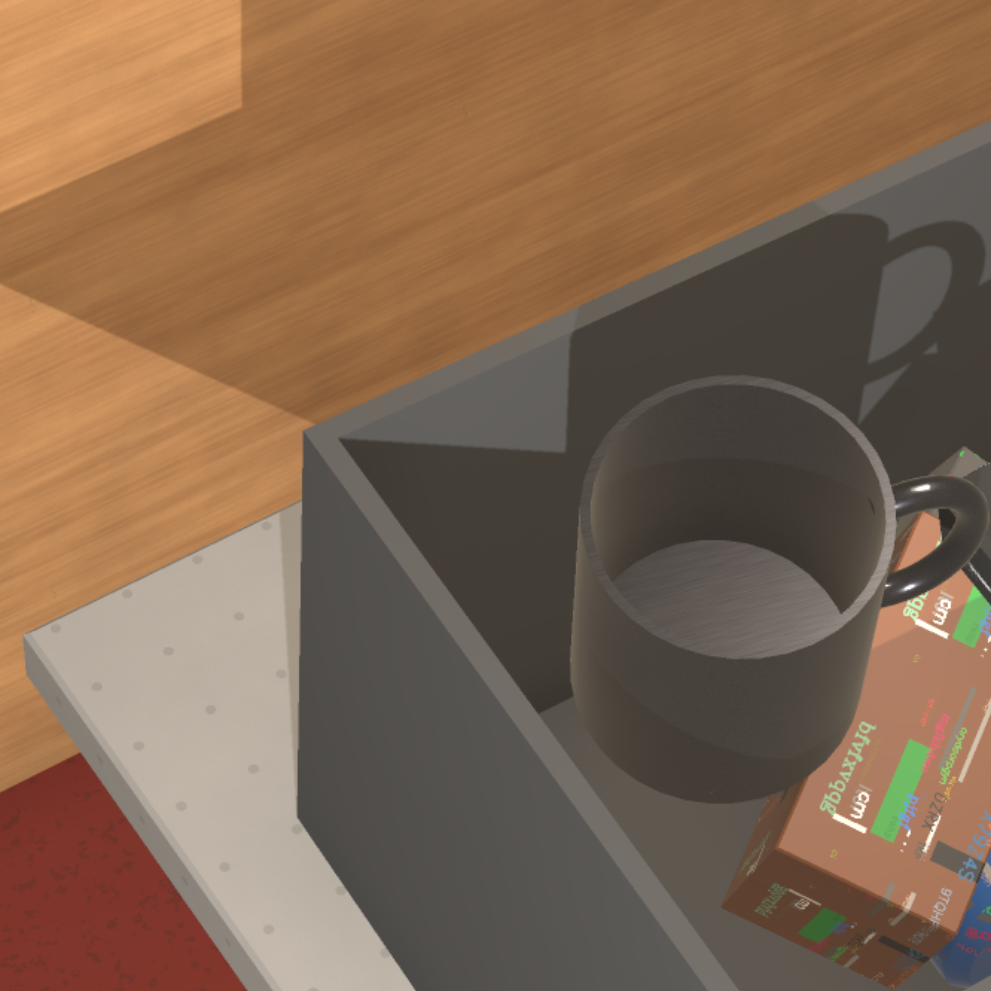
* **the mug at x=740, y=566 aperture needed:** 0.1 metres
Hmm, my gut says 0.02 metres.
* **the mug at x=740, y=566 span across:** 0.1 metres
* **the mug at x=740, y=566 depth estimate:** 1.26 metres
